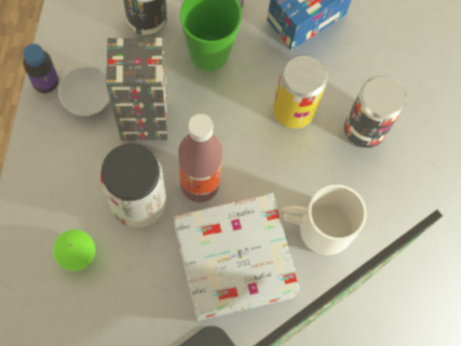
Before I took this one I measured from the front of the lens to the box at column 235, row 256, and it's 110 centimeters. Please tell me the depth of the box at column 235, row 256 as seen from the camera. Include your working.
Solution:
Depth = 110.0 cm (as stated)
There's nothing to calculate: the depth is 110.0 cm.
